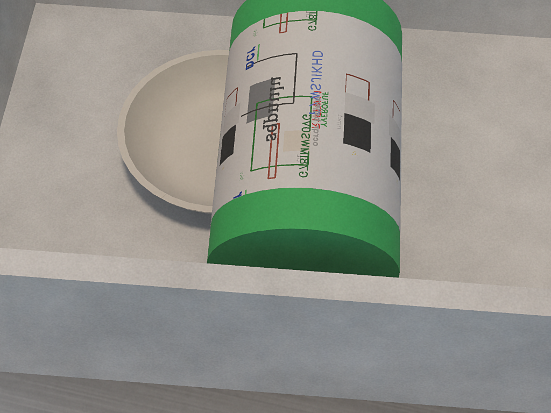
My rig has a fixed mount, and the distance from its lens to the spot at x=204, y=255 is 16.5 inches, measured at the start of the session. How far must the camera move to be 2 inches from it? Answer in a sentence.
Going by the figure you gave, it's 14.5 inches.

